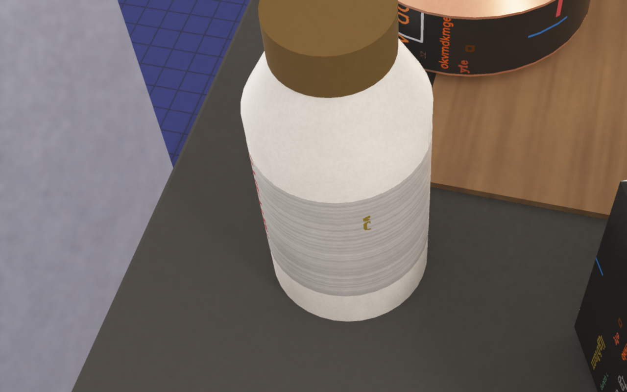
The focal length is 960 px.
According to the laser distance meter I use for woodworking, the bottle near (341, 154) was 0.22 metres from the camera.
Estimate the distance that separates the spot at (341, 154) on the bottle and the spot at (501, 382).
It comes to 0.091 metres.
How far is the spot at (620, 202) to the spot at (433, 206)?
0.092 metres
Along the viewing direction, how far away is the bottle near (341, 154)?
Using the given value, 0.22 metres.
